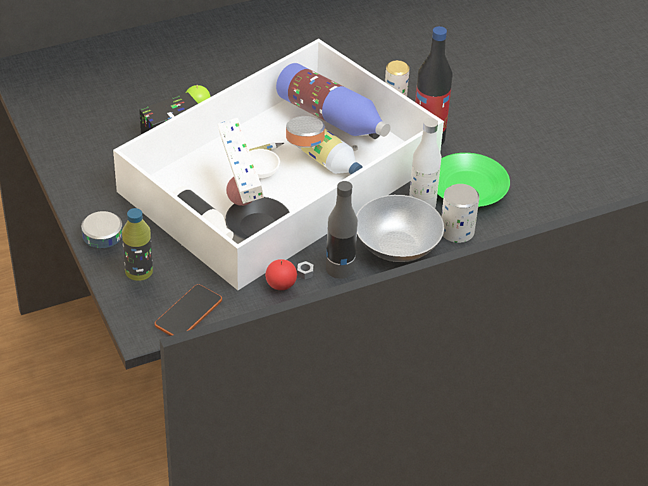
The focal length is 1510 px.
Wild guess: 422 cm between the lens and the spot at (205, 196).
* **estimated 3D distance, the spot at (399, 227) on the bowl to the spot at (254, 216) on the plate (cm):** 31
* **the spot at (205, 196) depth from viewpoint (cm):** 328
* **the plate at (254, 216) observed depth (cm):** 323
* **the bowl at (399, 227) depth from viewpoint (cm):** 322
